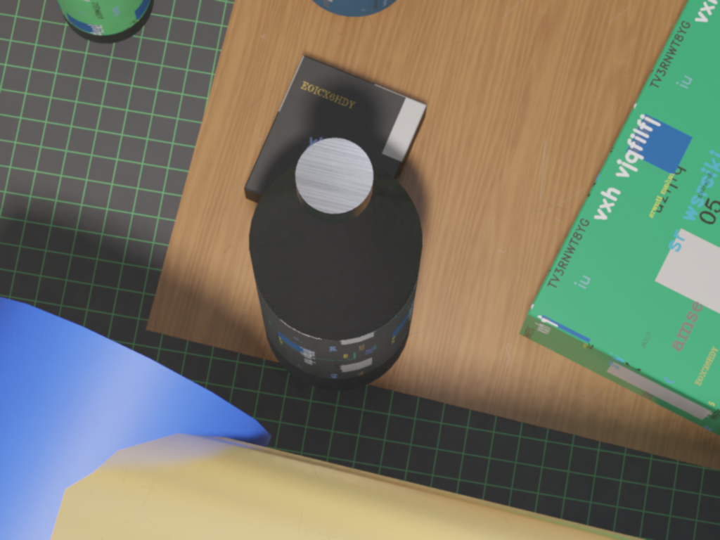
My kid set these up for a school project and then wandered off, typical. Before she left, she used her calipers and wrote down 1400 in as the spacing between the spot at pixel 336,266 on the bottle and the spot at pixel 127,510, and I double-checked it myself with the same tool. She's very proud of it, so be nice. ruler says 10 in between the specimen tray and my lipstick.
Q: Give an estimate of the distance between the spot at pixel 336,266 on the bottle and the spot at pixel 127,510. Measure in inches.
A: 1400 in can't be right. It looks like about 10.3 in.
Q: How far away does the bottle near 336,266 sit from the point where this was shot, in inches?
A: 36.5 in.
